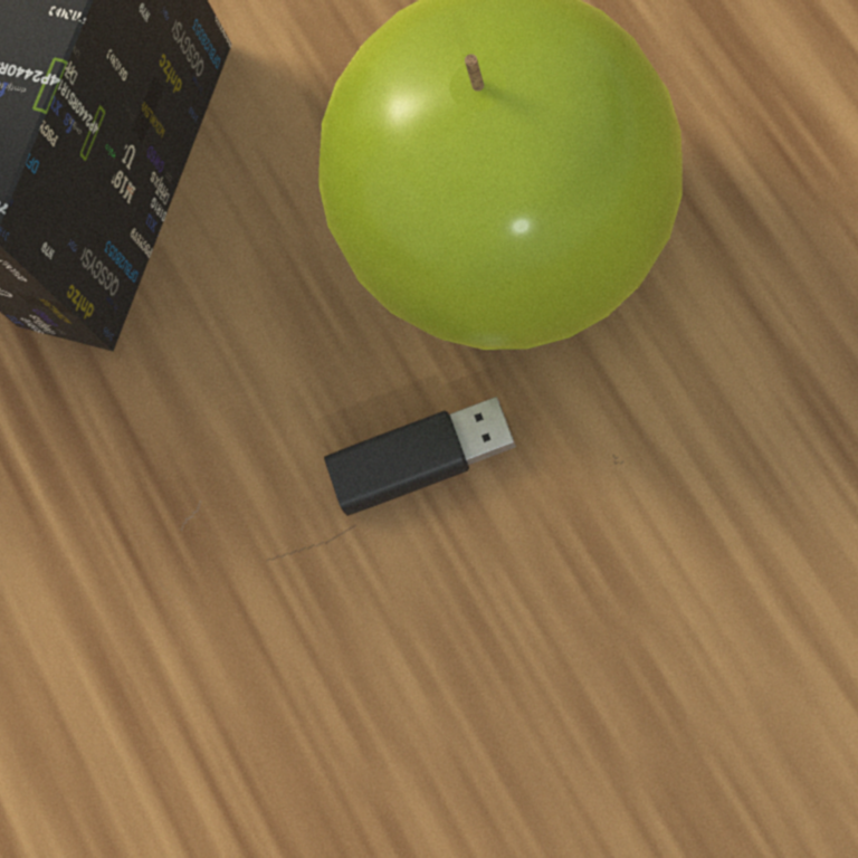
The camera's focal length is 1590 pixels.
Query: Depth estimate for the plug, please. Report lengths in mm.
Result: 366 mm.
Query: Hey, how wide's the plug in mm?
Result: 15 mm.
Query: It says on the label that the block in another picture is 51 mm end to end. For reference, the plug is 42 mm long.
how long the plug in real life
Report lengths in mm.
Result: 42 mm.
